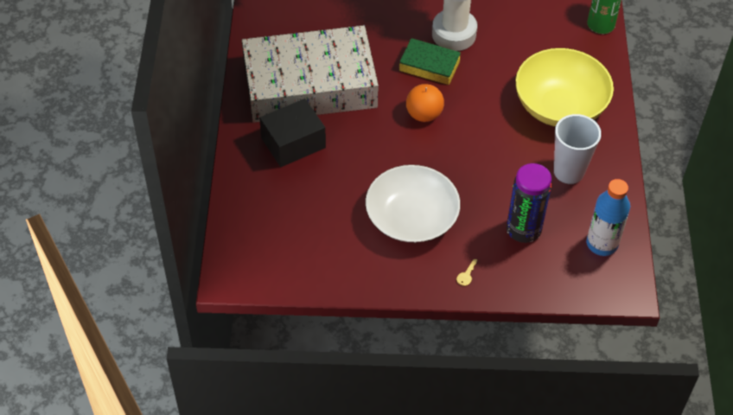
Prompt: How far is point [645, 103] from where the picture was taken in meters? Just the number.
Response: 3.18

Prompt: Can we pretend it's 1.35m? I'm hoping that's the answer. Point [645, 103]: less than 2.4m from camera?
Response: no

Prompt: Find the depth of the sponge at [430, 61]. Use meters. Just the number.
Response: 2.37

